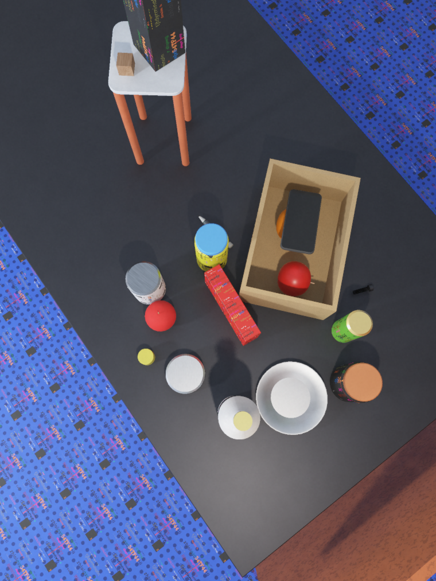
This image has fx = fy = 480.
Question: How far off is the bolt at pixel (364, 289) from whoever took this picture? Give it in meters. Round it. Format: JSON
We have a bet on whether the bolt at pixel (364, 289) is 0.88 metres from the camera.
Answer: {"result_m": 1.1}

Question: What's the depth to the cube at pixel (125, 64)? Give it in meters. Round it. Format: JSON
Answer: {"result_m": 0.86}

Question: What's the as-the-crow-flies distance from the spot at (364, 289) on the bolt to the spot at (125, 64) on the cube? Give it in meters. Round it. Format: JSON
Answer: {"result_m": 0.68}

